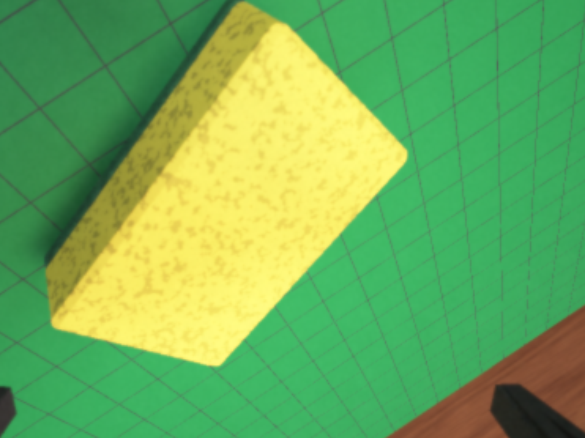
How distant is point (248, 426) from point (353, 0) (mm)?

About 237 mm.

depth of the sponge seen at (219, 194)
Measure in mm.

Roughly 131 mm from the viewpoint.

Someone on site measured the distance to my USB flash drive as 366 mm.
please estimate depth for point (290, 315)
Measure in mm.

Close to 235 mm.

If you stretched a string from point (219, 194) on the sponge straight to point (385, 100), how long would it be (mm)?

I'd say 87 mm.

